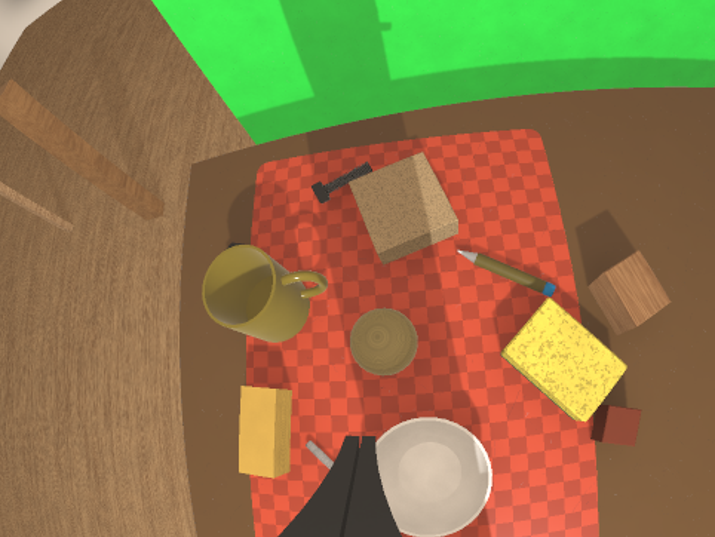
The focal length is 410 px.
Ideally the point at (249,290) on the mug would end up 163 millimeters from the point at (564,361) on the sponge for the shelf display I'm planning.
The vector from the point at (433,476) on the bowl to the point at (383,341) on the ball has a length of 153 millimeters.
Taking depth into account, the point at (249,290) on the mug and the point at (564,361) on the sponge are 354 millimeters apart.
